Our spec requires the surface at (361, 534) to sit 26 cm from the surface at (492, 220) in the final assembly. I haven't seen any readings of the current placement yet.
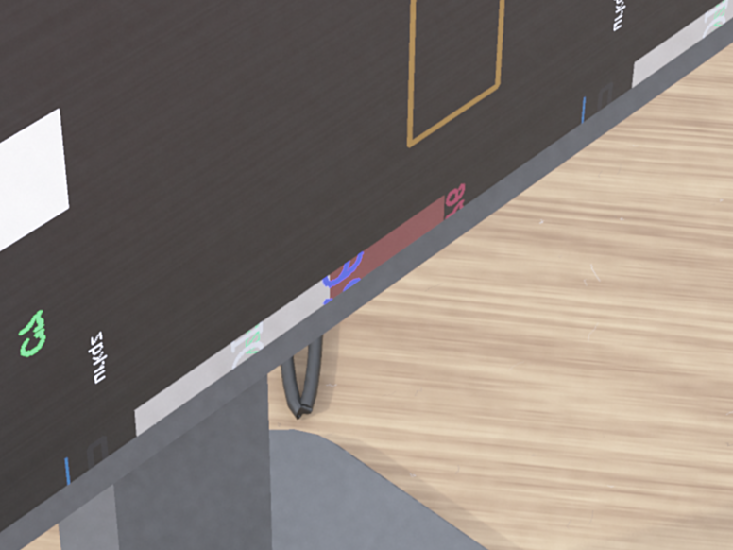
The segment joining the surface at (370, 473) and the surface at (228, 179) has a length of 24 cm.
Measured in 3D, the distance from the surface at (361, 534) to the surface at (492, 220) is 17 cm.
